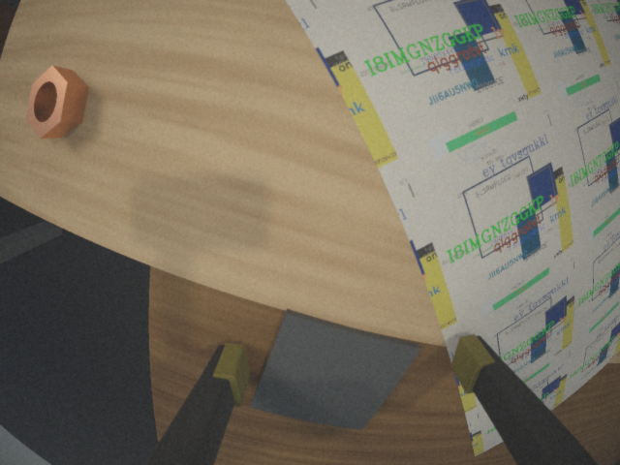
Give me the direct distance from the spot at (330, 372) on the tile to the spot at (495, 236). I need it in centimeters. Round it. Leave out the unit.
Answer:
9
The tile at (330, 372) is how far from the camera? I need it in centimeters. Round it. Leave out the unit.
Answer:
11
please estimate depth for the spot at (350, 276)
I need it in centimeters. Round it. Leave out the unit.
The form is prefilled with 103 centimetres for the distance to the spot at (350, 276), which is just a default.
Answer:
10
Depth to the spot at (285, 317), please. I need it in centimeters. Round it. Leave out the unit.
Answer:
10
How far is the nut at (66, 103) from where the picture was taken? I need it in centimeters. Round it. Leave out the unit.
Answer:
7
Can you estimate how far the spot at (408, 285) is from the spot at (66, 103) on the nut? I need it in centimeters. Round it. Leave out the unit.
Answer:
15
